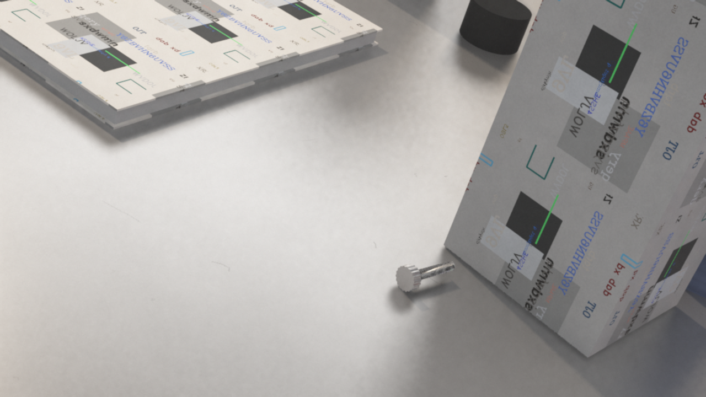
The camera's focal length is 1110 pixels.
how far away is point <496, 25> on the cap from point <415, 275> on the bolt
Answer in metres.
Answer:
0.249 meters
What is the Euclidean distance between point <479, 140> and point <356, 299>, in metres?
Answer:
0.156 meters
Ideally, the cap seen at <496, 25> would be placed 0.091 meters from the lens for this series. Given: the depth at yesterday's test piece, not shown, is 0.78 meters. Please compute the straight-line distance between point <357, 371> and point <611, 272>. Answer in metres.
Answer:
0.097 meters
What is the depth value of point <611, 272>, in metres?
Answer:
0.382 meters
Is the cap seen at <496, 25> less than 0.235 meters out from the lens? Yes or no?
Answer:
No
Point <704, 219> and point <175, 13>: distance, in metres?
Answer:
0.258 meters
